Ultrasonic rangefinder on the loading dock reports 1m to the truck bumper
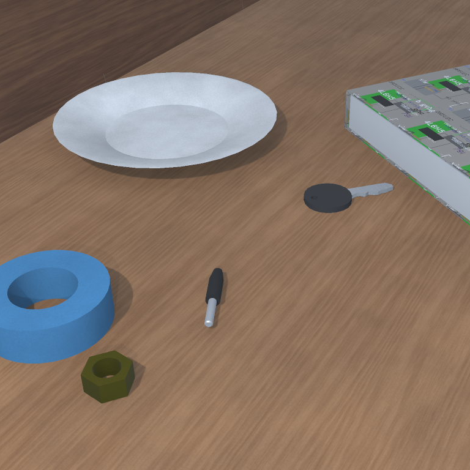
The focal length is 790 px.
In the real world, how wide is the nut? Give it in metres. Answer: 0.022m
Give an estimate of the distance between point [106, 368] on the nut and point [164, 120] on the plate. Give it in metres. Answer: 0.248m
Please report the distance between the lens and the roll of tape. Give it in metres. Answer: 0.343m
